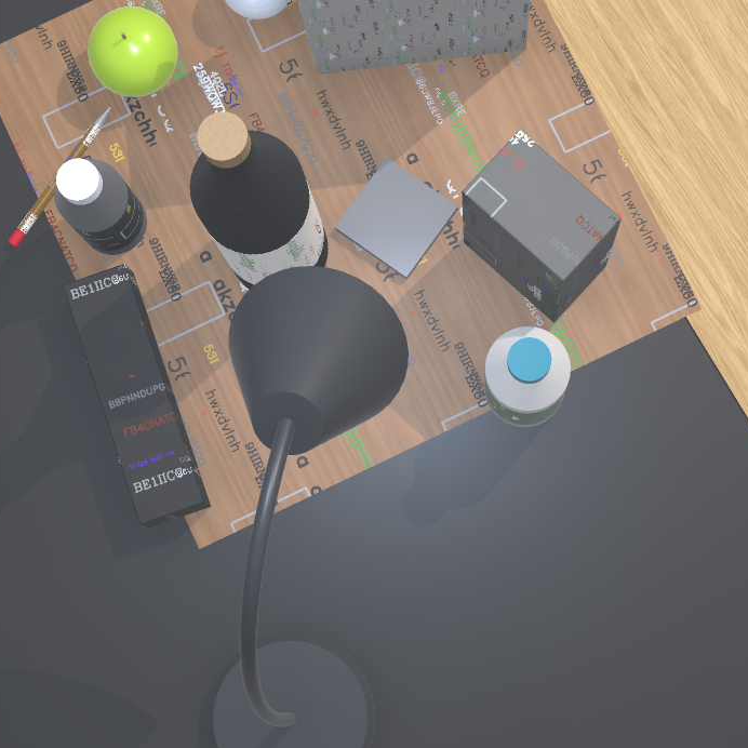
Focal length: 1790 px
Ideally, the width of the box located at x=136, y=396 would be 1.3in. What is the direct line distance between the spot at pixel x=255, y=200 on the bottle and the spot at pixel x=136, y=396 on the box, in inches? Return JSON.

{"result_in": 9.4}

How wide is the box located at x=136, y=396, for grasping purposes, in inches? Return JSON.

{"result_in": 2.1}

